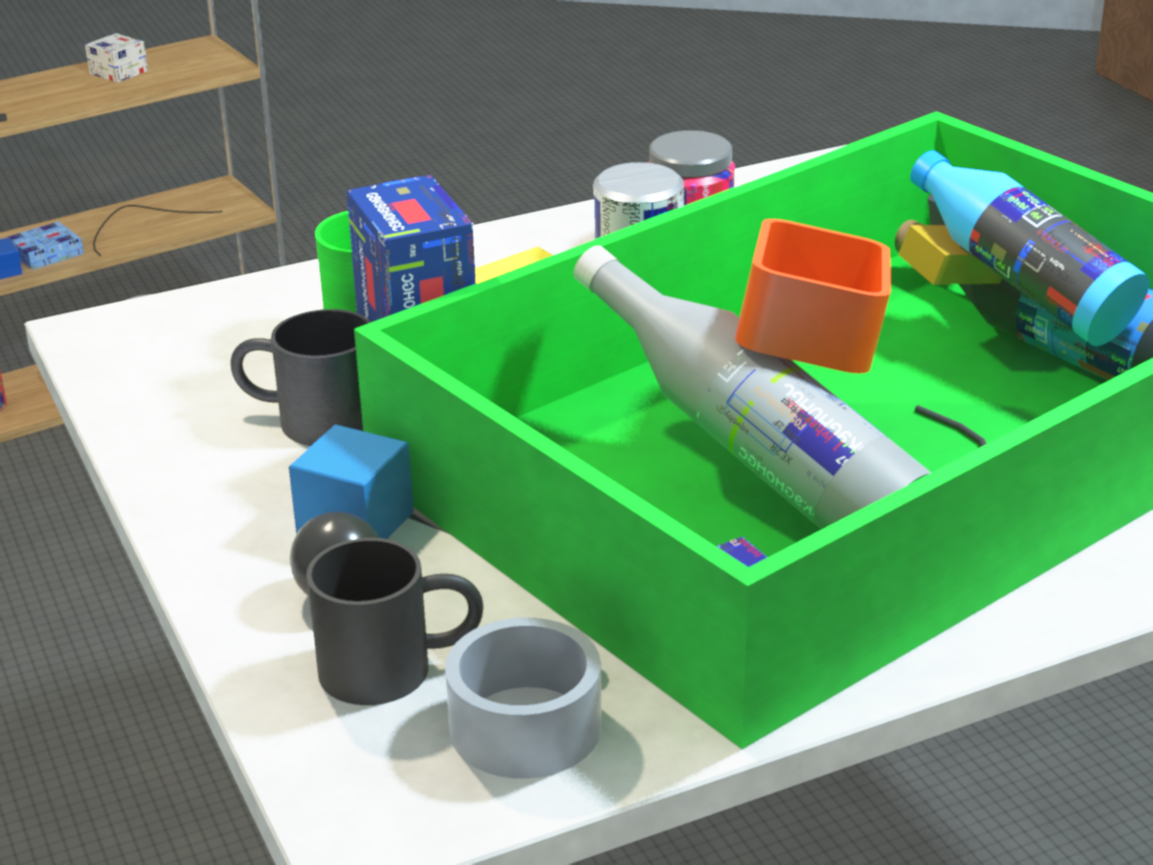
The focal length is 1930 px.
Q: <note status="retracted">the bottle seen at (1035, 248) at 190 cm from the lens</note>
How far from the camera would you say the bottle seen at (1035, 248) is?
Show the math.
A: True span ≈ 20.9 cm
Endpoints: (915, 163), (1132, 319)
Span in pixels = √((1132 − 915)² + (319 − 163)²) = 267 px
Depth = focal length × true span ÷ span in pixels = 1930 × 20.9 ÷ 267 = 151.1 cm
